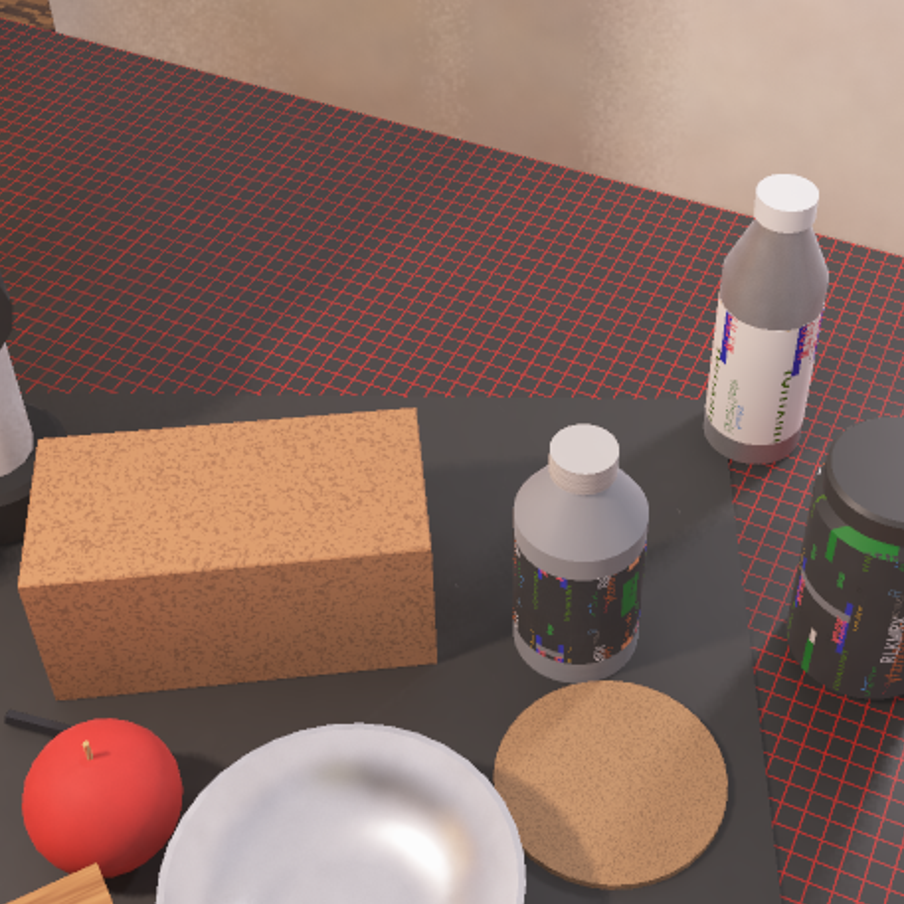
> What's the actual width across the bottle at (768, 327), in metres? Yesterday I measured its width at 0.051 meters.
0.051 meters
